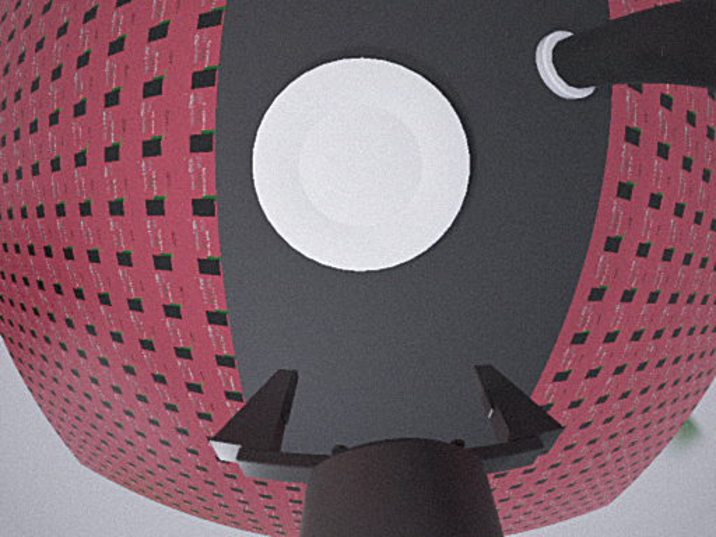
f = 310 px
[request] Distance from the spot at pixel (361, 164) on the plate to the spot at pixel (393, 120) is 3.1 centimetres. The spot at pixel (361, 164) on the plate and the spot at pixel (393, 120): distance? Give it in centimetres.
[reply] 3.1 centimetres.
